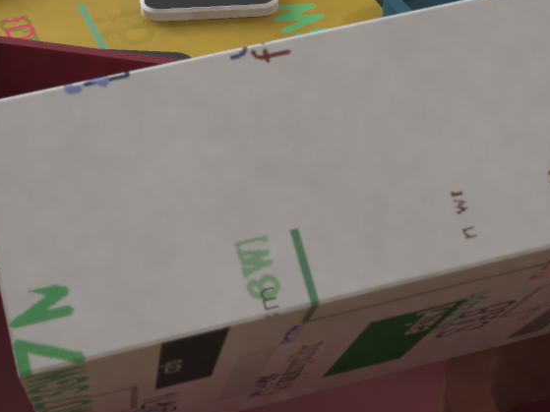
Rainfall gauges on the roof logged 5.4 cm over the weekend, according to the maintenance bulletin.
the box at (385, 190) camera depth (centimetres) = 28.9
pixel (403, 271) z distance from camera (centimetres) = 28.5
